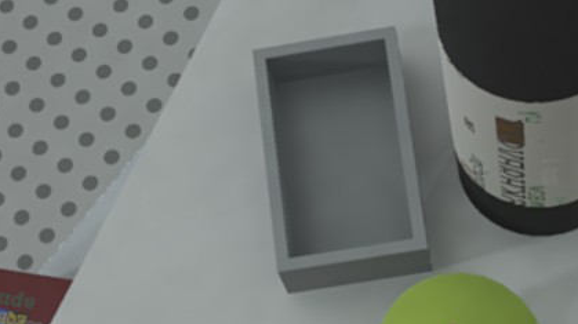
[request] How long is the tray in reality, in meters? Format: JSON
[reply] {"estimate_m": 0.129}
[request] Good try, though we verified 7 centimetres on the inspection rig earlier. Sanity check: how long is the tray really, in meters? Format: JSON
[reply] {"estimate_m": 0.07}
